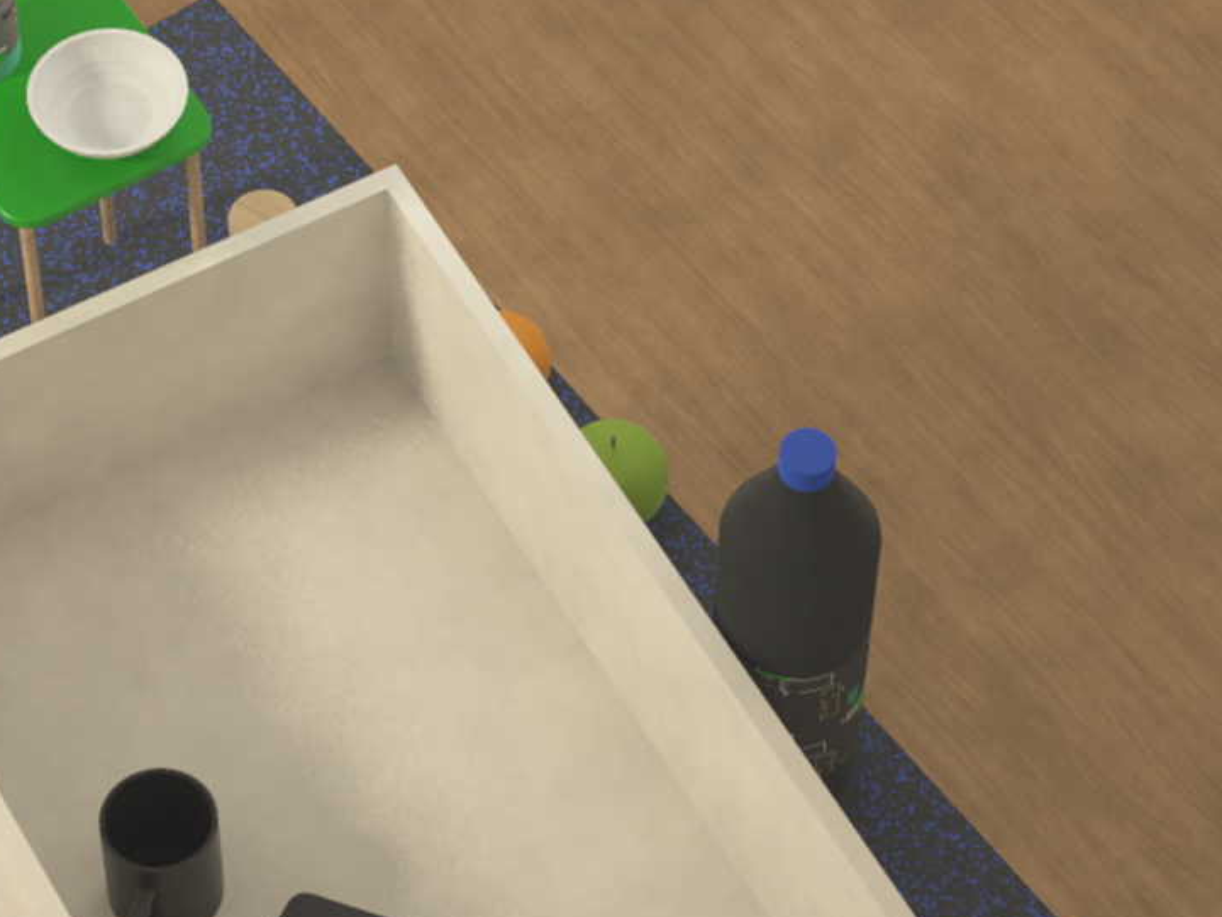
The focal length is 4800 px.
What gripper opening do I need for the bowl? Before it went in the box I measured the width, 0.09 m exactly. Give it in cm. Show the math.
True span ≈ 9.0 cm, as given
Answer: 9.0 cm
